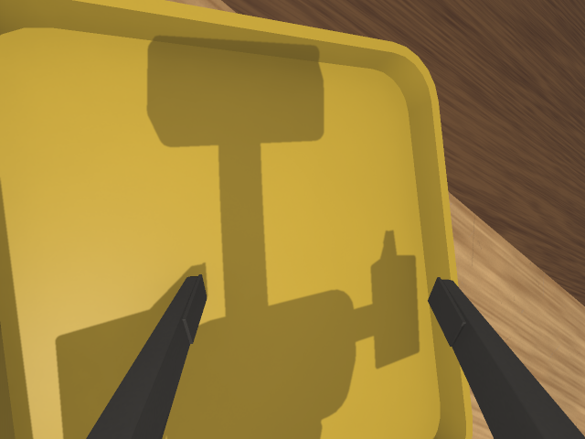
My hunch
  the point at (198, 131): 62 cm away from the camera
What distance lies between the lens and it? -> Roughly 10.2 cm
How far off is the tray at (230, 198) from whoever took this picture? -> Roughly 10.6 cm
